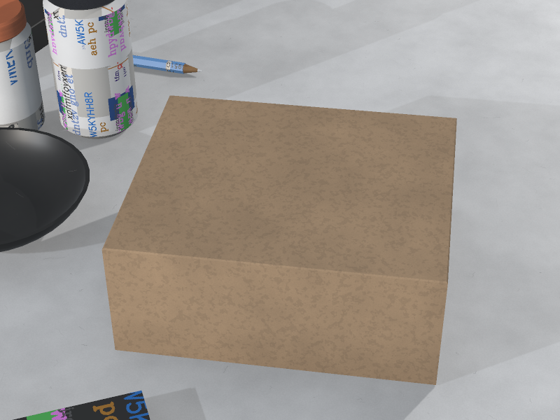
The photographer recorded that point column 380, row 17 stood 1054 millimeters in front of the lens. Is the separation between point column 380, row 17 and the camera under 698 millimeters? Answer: no
